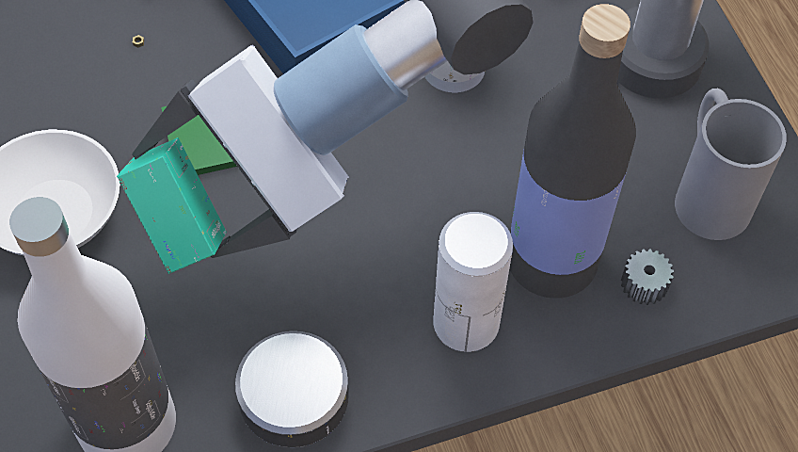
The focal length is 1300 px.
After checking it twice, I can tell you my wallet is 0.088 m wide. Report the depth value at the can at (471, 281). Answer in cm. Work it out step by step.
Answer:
Physical span: about 5.0 cm
Opposite edges: (437, 279), (505, 284)
Span in the image = sqrt((505 - 437)^2 + (284 - 279)^2) = 68 px
Depth = focal length * physical span / span in the image = 1300 * 5.0 / 68 = 95.6 cm
